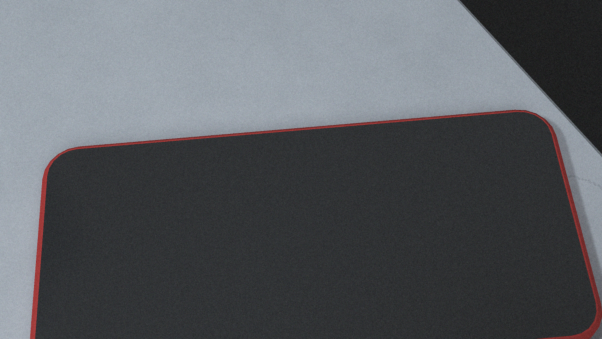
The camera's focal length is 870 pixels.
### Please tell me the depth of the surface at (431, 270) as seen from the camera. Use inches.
9.8

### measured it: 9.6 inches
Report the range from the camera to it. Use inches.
9.6

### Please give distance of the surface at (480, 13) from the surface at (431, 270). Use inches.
31.4

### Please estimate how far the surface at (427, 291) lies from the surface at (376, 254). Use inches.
0.7

